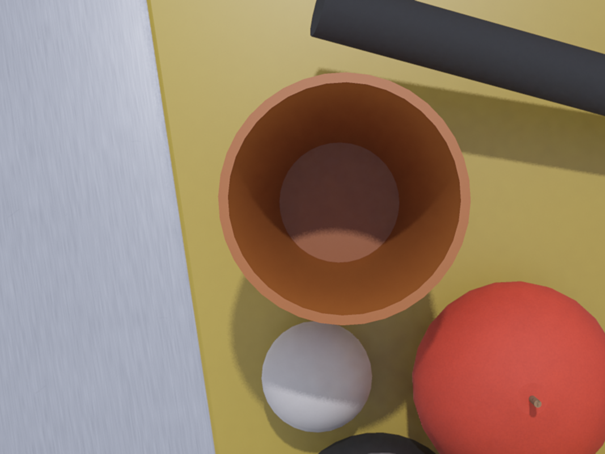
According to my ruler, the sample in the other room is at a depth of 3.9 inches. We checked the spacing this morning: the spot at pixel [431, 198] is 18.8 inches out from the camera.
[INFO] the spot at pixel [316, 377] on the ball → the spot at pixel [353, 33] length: 6.1 inches.
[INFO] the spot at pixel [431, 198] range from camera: 18.8 inches.
